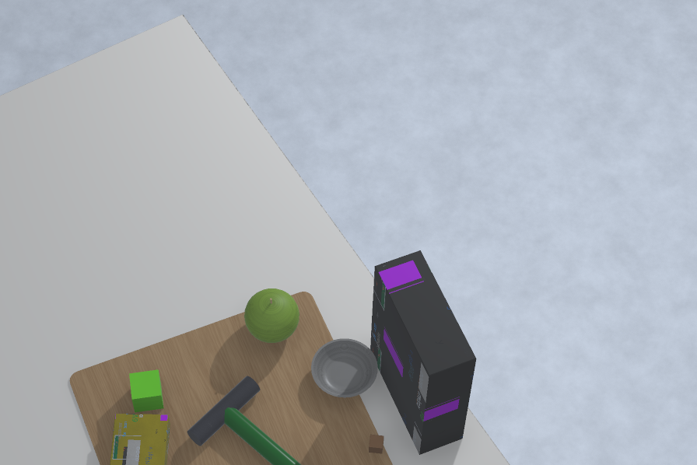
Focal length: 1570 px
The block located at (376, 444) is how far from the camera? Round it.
About 2 metres.
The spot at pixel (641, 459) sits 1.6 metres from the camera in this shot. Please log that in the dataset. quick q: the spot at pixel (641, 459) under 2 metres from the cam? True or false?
True.
